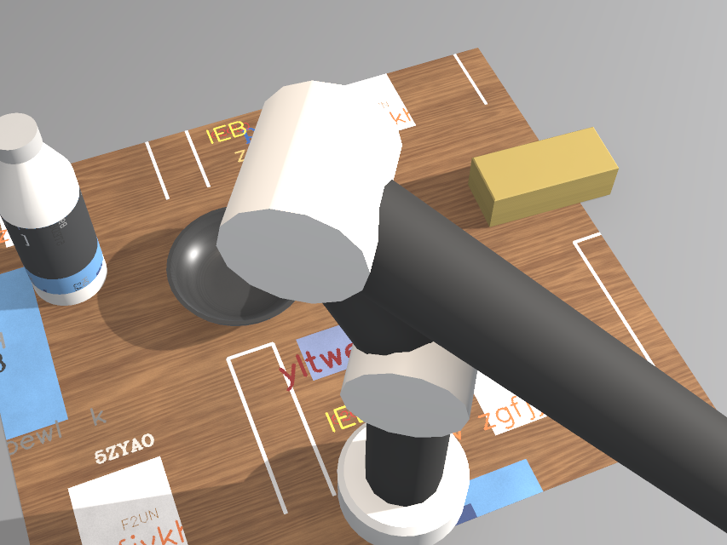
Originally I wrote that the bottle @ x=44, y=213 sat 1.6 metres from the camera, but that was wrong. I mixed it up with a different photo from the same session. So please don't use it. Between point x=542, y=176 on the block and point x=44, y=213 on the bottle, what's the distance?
They're about 0.354 metres apart.
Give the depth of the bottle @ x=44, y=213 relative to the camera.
0.648 metres or so.
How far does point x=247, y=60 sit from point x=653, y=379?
The distance is about 0.521 metres.
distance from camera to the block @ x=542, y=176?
I'd say 0.762 metres.
